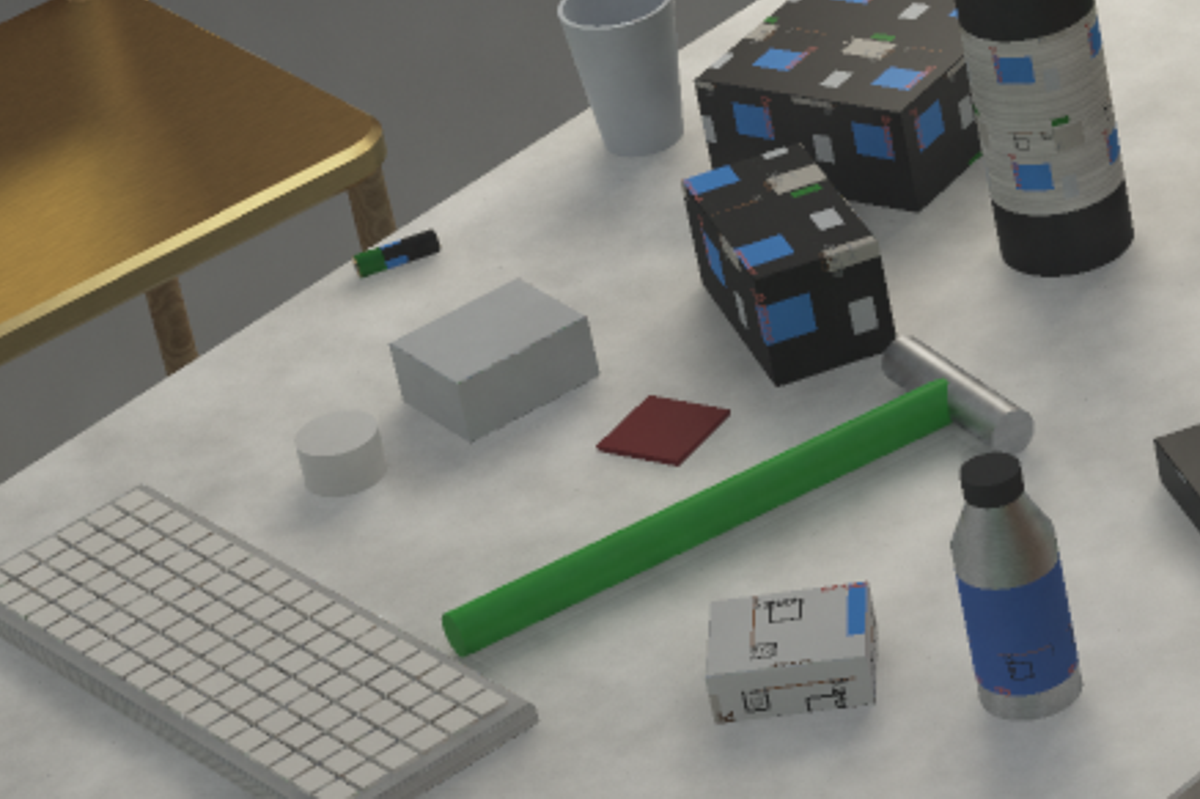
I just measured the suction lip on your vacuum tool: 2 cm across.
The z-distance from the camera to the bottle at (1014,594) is 269 cm.
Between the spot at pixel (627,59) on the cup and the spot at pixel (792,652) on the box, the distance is 60 cm.
